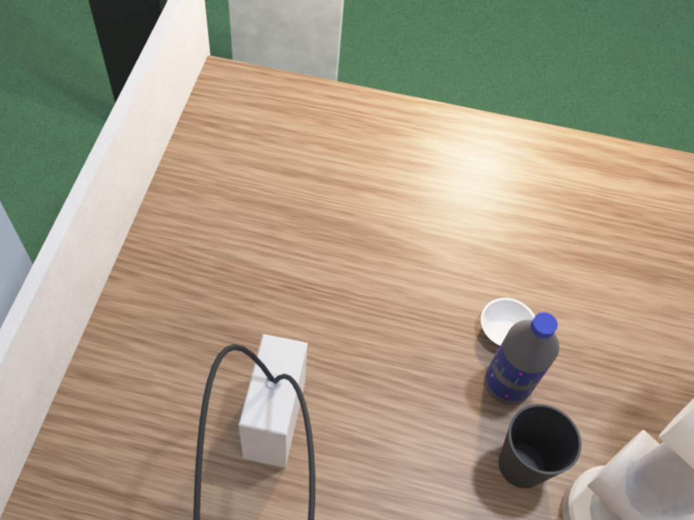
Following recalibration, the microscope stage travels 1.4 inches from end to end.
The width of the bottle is 2.6 inches.
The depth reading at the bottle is 39.5 inches.
